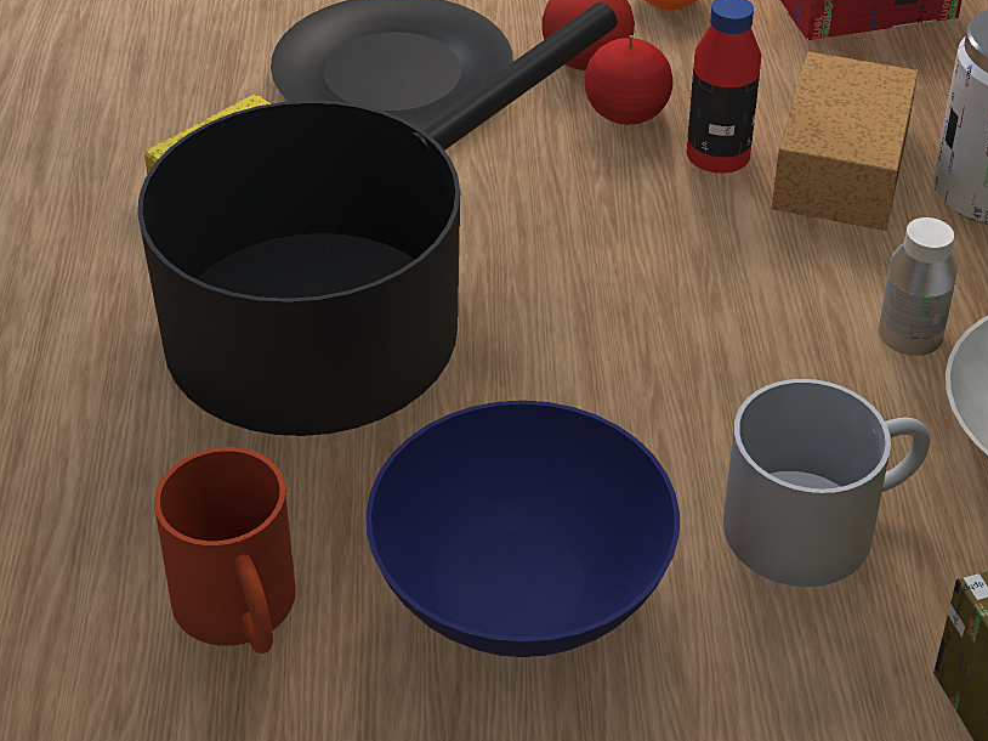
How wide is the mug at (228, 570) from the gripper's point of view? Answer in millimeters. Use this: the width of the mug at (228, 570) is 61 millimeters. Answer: 61 millimeters wide.
